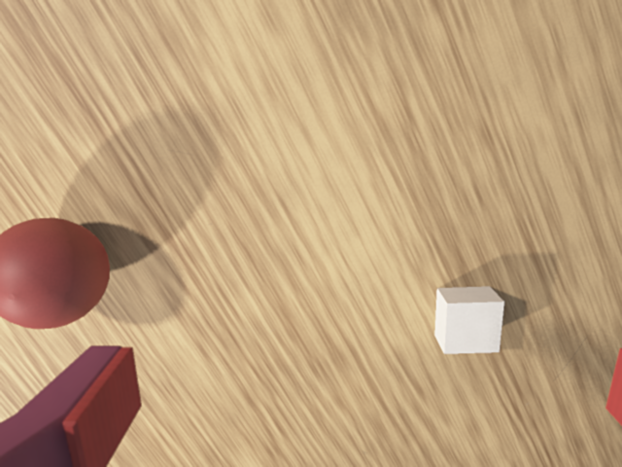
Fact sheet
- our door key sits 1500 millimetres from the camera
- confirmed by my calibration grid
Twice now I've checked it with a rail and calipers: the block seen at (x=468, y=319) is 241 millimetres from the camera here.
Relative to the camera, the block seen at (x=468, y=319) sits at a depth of 241 millimetres.
